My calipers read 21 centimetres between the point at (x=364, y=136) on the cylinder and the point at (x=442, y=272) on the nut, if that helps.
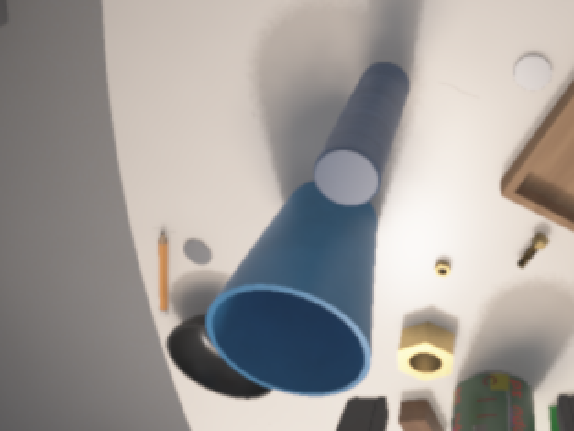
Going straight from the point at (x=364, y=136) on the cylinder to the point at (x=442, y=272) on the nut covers 21 centimetres.
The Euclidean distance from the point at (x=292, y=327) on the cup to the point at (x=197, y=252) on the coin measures 14.2 centimetres.
